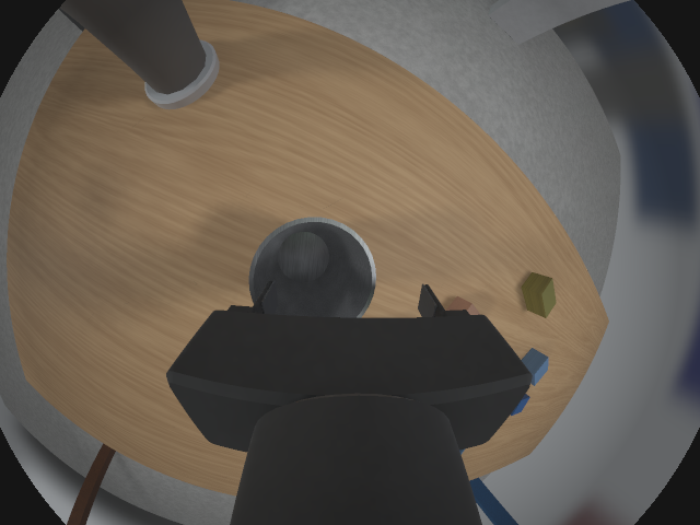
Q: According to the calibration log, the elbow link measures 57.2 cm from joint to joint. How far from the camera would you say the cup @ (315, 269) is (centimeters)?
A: approx. 25 cm
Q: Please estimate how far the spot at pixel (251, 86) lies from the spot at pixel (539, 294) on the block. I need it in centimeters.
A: approx. 50.4 cm
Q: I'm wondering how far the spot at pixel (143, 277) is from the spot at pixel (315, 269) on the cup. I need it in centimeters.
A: approx. 20.4 cm
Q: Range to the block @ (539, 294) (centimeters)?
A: approx. 31.4 cm
